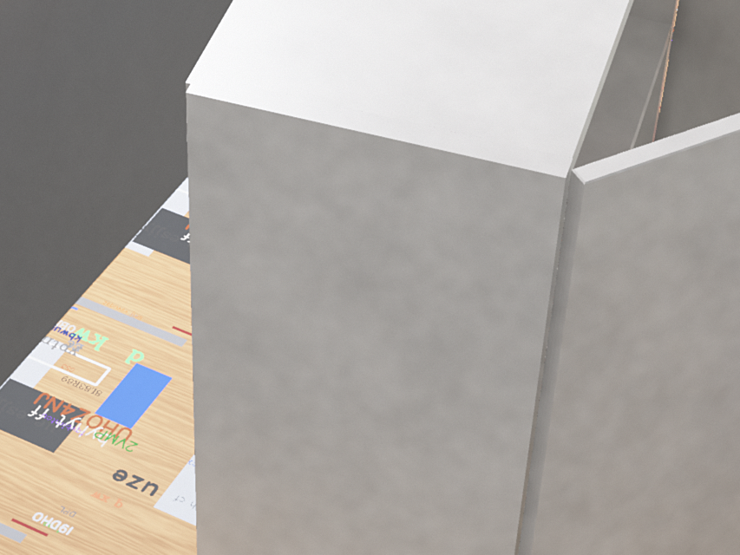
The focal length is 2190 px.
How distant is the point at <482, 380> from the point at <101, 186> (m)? 0.99
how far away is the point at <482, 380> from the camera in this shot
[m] 1.35
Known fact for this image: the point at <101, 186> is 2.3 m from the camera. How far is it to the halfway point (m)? 1.15
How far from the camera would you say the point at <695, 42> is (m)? 1.74
